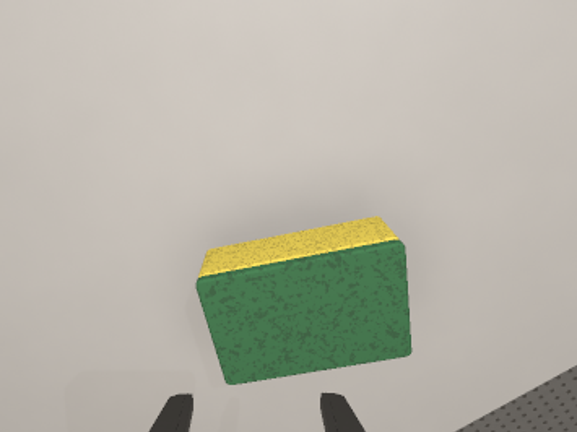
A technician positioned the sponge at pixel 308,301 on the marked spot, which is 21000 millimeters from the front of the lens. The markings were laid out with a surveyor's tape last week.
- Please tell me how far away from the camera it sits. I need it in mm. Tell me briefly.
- About 177 millimeters, going by the photo. Is 21000 millimeters a typo?
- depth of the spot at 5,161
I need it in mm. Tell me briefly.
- The camera is 191 millimeters from the spot at 5,161.
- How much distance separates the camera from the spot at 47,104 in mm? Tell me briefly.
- About 186 millimeters from the camera.
